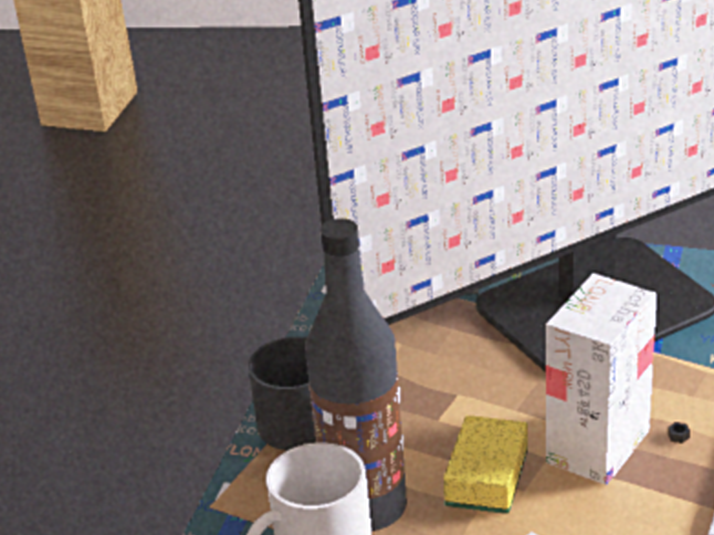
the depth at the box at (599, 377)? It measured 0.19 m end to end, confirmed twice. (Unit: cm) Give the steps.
Physical span = 19.0 cm (given)
Endpoints: (592, 478), (603, 278)
Span in pixels = sqrt((603 - 592)**2 + (478 - 278)**2) = 200 px
Focal length ~ 1600 px
Depth = focal length * physical span / span in pixels = 1600 * 19.0 / 200 = 152.0 cm
